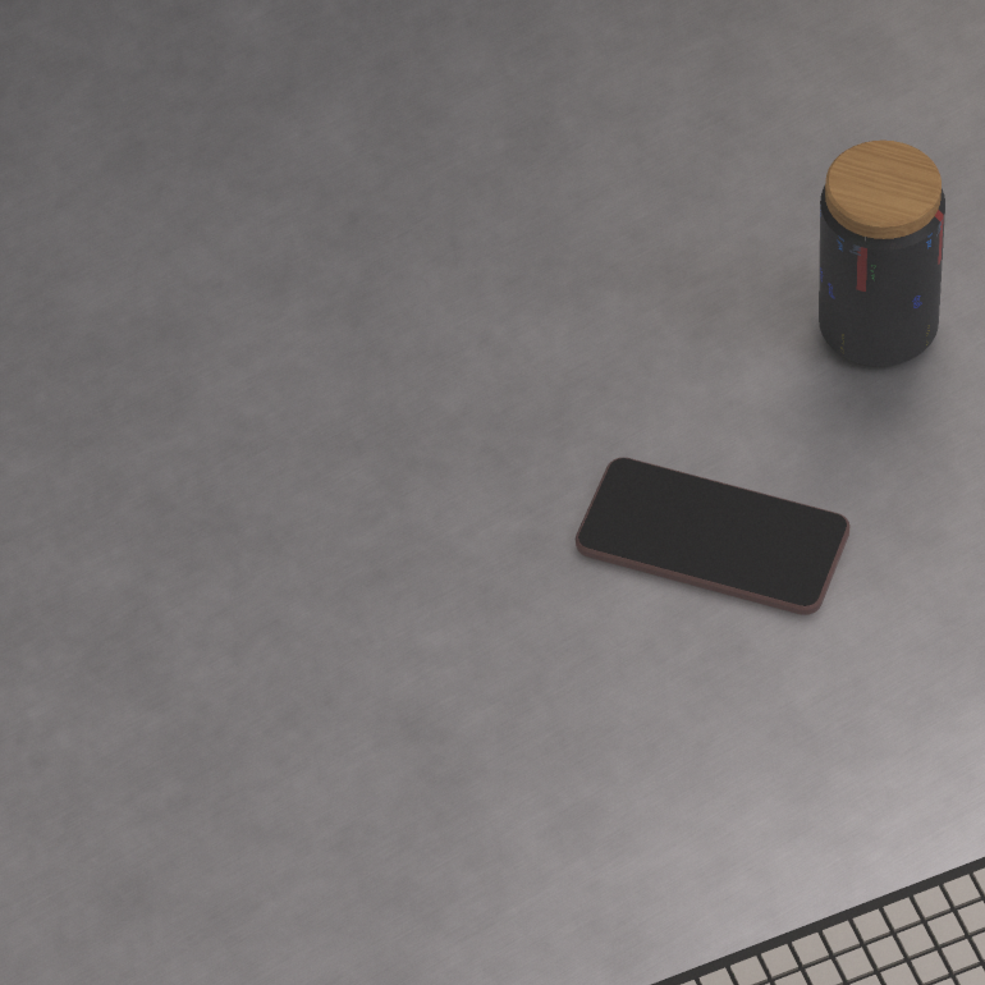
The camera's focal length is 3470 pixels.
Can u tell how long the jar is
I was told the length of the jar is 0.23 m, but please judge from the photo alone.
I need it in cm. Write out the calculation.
Distance ≈ 218.5 cm
Endpoints: (879, 365), (883, 141)
Span in pixels = √((883 − 879)² + (365 − 141)²) = 224 px
True span = distance × span in pixels / focal length = 218.5 × 224 / 3470 = 14.1 cm
